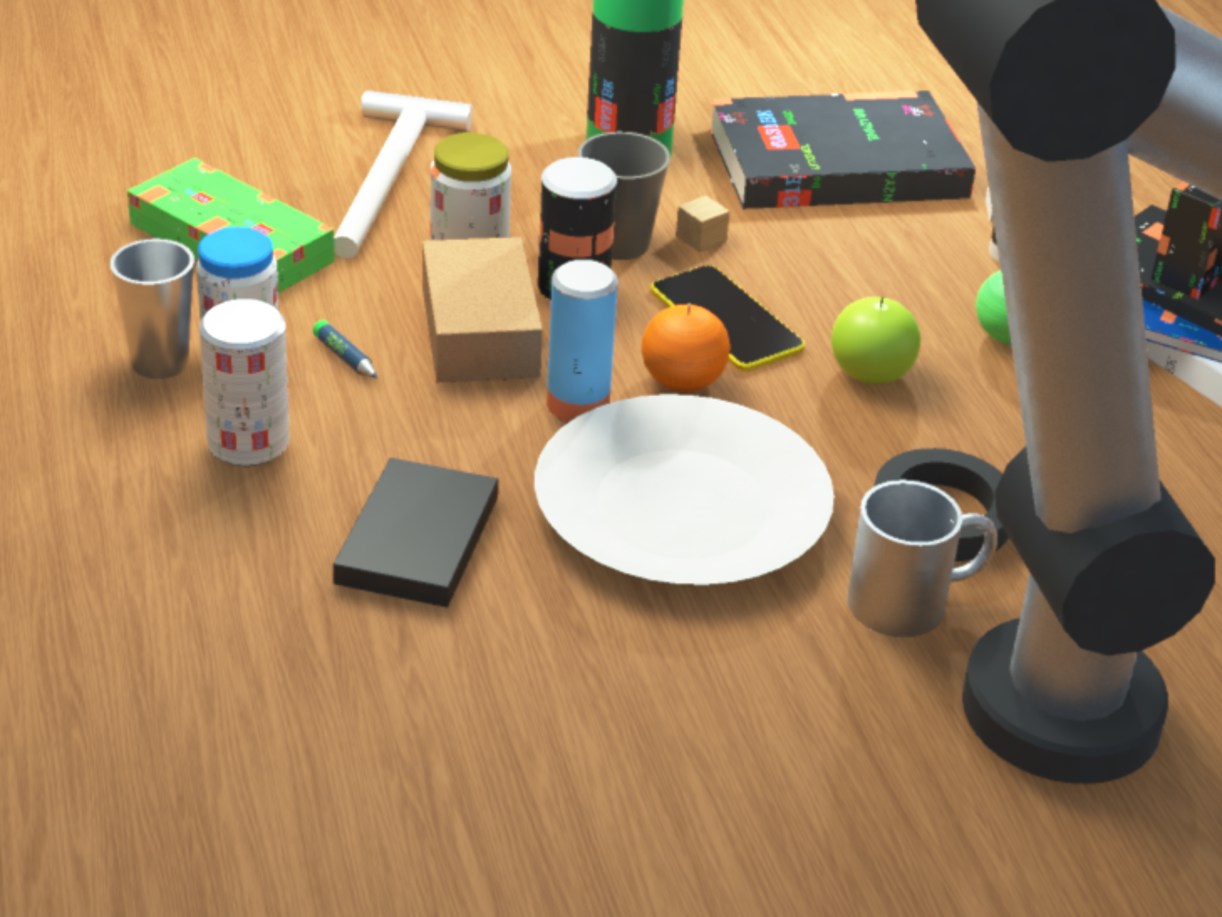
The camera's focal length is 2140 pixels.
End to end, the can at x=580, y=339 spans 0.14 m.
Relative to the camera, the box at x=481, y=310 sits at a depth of 1.9 m.
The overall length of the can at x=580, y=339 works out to 0.14 m.
